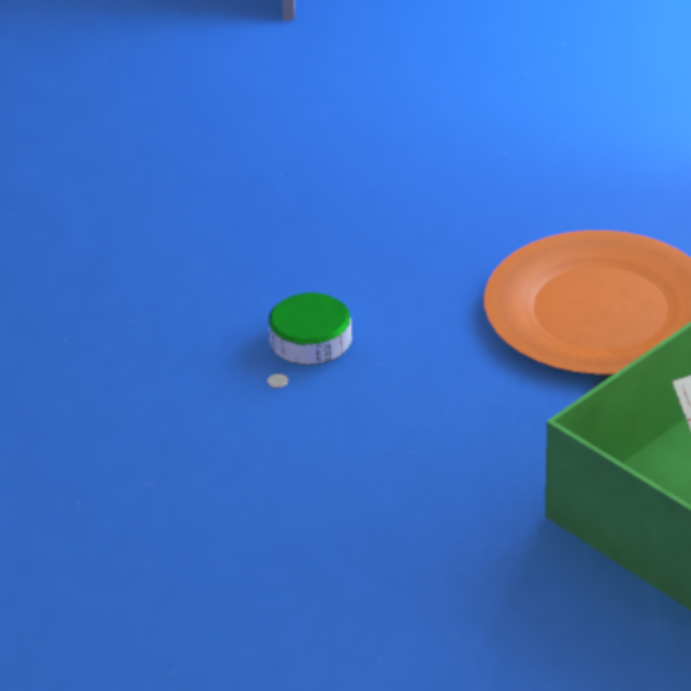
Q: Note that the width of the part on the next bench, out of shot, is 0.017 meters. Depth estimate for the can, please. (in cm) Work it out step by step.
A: Actual size: about 8.2 cm
Edge pixels: (269, 328), (350, 328)
Size in the image = 350 - 269 = 81 px
Focal length: about 2520 px
Distance = focal length * actual size / size in the image = 2520 * 8.2 / 81 = 255.1 cm
